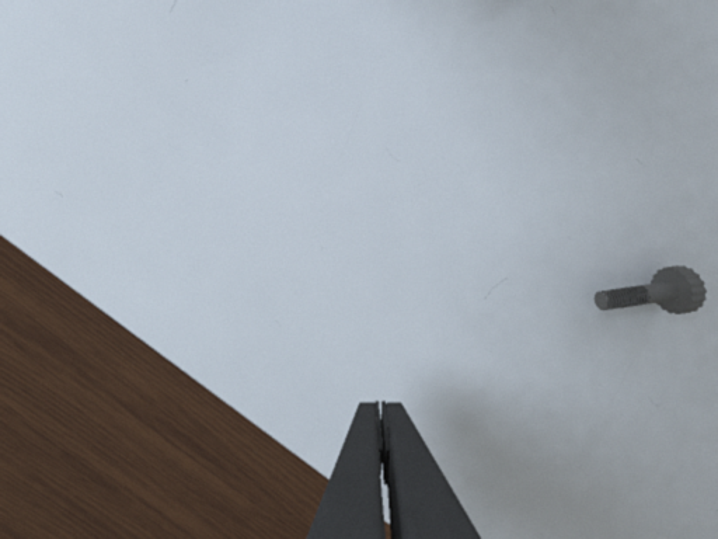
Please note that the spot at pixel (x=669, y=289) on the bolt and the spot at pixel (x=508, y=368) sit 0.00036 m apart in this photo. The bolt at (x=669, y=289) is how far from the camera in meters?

Roughly 0.179 m

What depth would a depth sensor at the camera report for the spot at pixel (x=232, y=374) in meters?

Roughly 0.189 m

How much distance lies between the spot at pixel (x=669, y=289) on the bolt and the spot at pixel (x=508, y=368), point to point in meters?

Roughly 0.086 m. The 0.00036 m figure must have the wrong number or unit.

